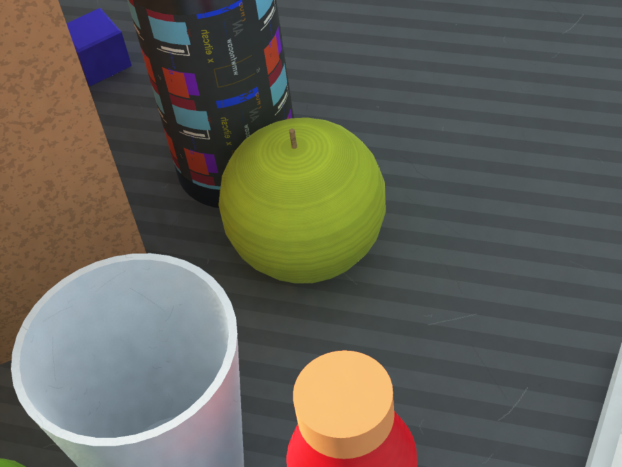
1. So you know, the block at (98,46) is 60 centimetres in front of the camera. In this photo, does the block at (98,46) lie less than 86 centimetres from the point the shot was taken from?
Yes
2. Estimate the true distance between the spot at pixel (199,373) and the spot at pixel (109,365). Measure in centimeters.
4
